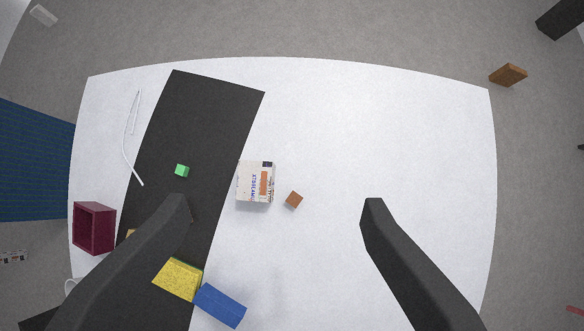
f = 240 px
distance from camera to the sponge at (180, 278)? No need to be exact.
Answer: 36 cm.
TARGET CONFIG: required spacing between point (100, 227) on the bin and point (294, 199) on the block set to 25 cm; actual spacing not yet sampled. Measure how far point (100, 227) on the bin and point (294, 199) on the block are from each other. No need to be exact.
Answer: 40 cm.
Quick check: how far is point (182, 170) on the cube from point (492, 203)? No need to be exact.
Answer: 65 cm.
